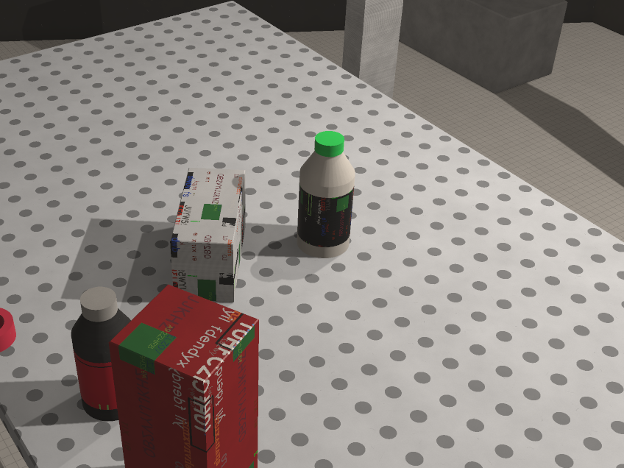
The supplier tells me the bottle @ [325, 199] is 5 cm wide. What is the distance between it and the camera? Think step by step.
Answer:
Physical size ≈ 5.0 cm (your figure)
Opposite edges: (298, 193), (352, 195)
Size in the image = √((352 - 298)² + (195 - 193)²) = 54 px
Focal length ≈ 920 px
Distance from the camera = focal length · physical size / size in the image = 920 · 5.0 / 54 = 85.2 cm
